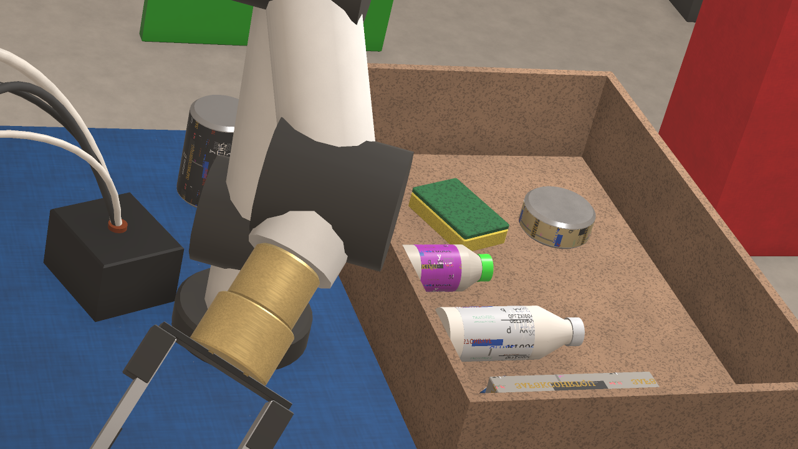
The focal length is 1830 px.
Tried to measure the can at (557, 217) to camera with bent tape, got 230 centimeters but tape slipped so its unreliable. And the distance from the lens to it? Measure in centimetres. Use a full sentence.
The camera is separated from the can at (557, 217) by 208 centimeters.
